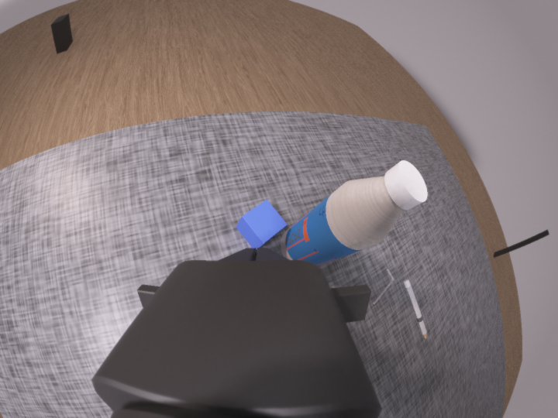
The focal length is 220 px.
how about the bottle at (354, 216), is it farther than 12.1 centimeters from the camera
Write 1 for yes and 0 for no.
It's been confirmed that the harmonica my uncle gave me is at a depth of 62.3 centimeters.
1
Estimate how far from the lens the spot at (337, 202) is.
Around 15.5 centimeters
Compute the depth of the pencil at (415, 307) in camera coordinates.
Around 27.9 centimeters
